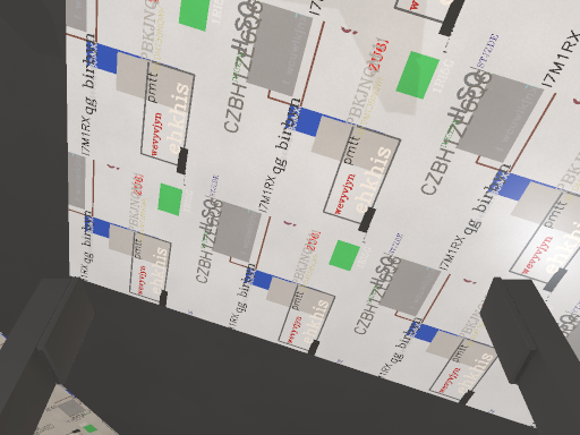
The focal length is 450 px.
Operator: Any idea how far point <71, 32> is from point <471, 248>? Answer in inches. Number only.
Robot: 7
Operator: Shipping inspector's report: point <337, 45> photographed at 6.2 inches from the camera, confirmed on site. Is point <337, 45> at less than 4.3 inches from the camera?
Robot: no
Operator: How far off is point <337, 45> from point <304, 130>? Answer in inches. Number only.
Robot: 1.3
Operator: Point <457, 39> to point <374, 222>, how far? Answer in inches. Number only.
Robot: 3
